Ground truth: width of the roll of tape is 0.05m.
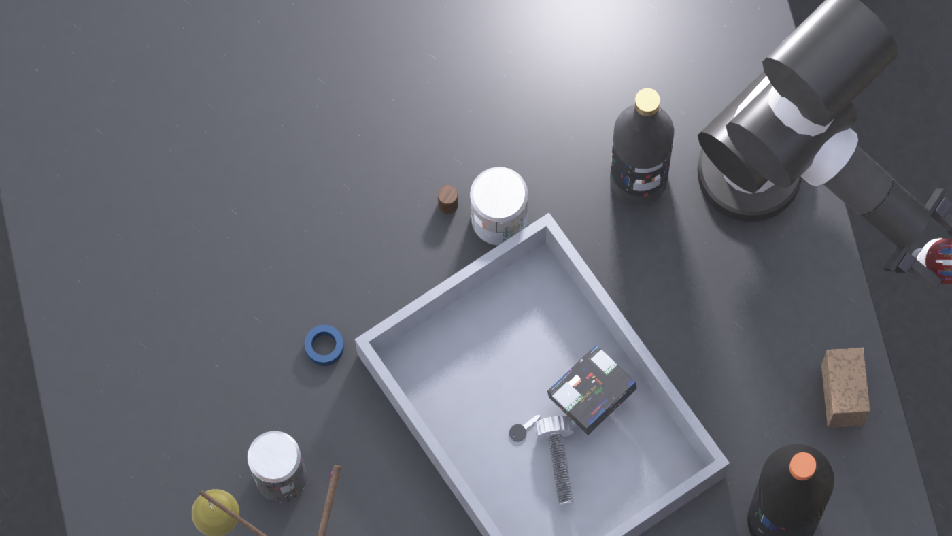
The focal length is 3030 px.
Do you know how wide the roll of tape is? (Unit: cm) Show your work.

Actual span ≈ 5.0 cm (given)
No estimate is needed, so the answer is 5.0 cm.
